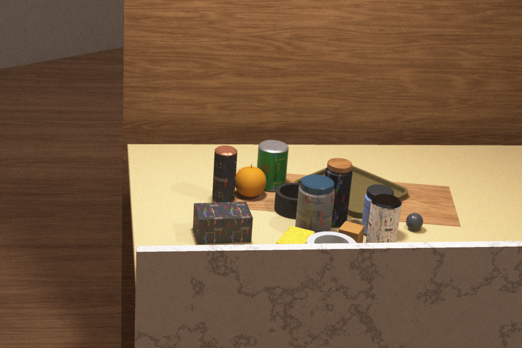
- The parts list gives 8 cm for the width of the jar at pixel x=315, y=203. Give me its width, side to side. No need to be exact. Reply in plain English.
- The jar at pixel x=315, y=203 has a width of 8 cm.
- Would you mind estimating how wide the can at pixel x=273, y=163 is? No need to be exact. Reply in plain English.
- The true width of the can at pixel x=273, y=163 is 7 cm.
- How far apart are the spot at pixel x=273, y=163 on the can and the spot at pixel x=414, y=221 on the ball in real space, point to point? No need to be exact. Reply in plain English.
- The distance from the spot at pixel x=273, y=163 on the can to the spot at pixel x=414, y=221 on the ball is 37 cm.
